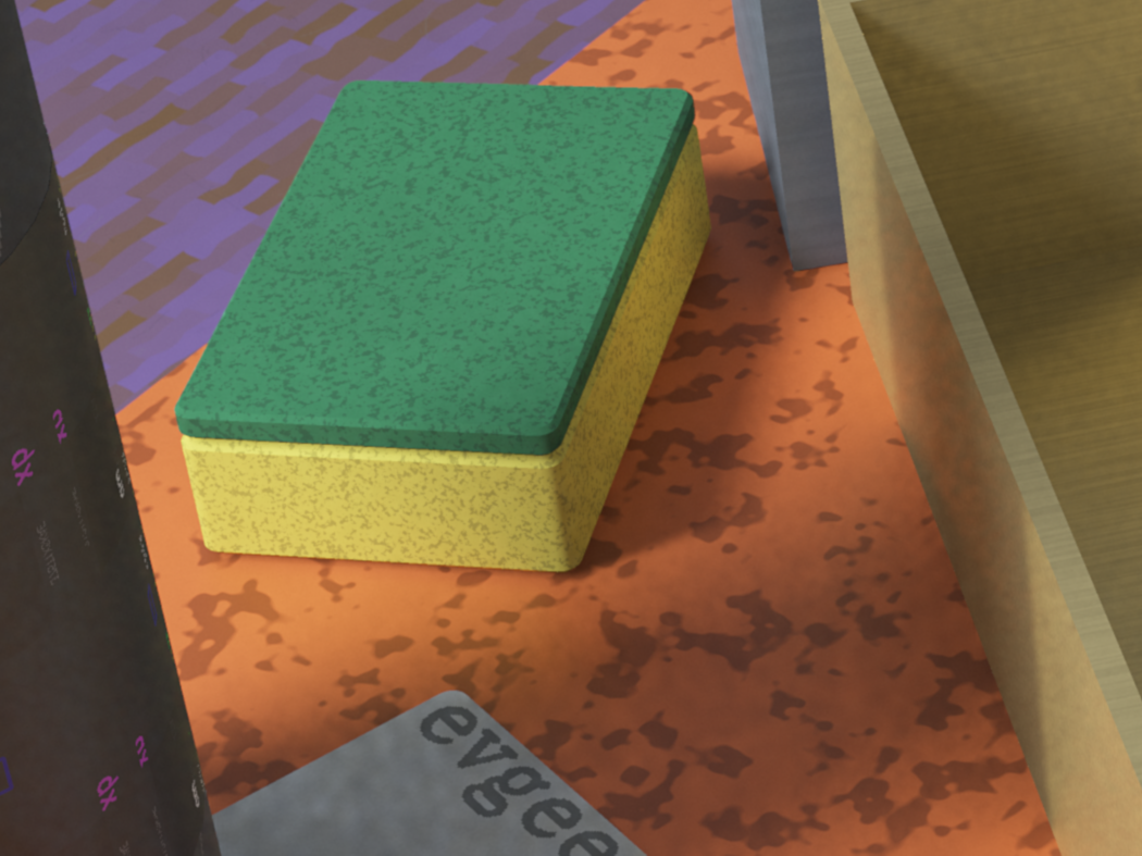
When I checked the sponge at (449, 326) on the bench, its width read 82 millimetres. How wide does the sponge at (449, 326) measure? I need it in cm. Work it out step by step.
True size ≈ 8.2 cm (from the question)
There's nothing to calculate: the width is 8.2 cm.
